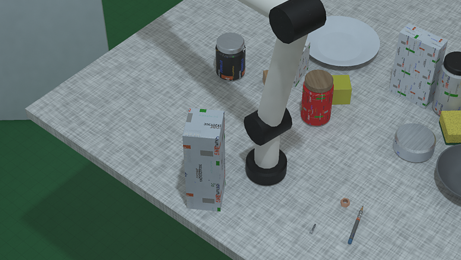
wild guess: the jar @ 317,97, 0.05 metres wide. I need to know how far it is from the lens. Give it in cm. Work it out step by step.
Actual span ≈ 6.3 cm
Endpoints: (302, 95), (332, 99)
Span in the image = sqrt((332 - 302)^2 + (99 - 95)^2) = 30 px
Focal length ≈ 780 px
Distance = focal length * actual span / span in the image = 780 * 6.3 / 30 = 163.8 cm
